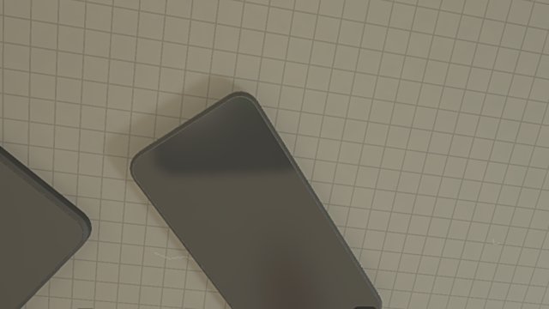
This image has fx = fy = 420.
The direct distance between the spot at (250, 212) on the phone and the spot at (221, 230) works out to 0.017 m.
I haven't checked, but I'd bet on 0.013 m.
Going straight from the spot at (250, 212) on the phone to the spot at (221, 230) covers 0.017 m.
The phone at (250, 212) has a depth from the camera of 0.206 m.
